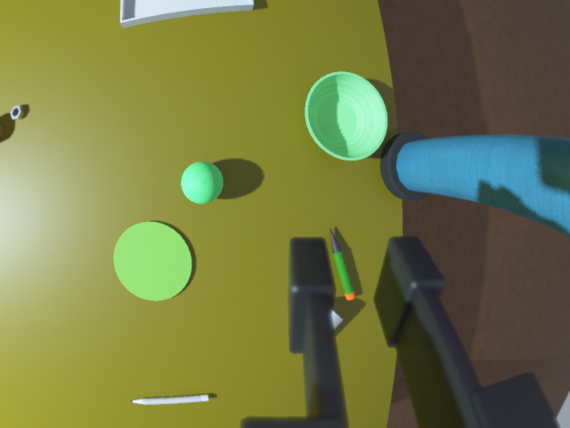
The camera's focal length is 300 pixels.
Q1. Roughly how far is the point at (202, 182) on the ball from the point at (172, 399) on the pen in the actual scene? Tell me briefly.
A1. About 11.4 in.

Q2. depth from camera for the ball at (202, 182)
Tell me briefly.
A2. Close to 10.6 in.

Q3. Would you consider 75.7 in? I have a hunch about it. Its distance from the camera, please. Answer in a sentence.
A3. I'd say 10.6 in.

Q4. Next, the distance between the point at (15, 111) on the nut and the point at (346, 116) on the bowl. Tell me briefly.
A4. Roughly 16.2 in in a straight line.

